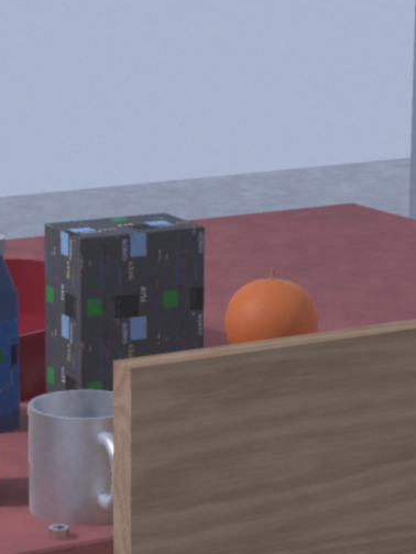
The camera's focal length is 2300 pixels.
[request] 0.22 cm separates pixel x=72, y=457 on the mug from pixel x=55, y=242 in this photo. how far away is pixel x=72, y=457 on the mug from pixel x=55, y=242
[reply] About 0.22 m, going by the photo. Is 0.22 cm a typo?
